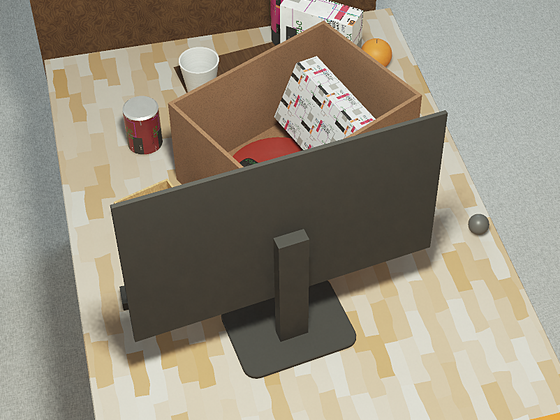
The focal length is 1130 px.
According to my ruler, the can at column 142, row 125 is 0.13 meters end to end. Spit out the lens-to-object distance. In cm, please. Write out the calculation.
Real size ≈ 13.0 cm (your figure)
Endpoints: (139, 96), (146, 154)
Apparent size = √((146 - 139)² + (154 - 96)²) = 58 px
Distance = focal length · real size / apparent size = 1130 · 13.0 / 58 = 253.3 cm
